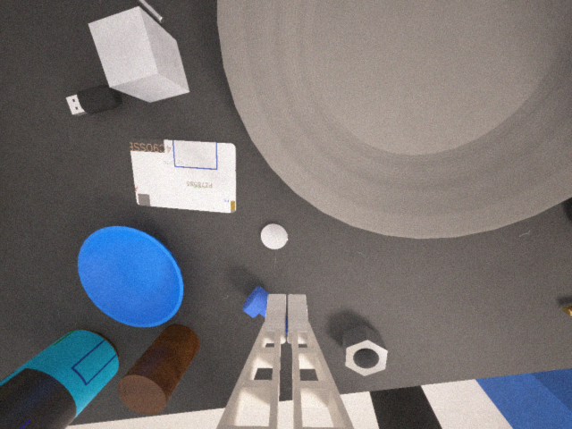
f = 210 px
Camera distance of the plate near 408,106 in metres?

The camera is 0.136 m from the plate near 408,106.

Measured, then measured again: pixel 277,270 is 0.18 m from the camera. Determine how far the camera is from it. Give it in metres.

It's 0.18 m away.

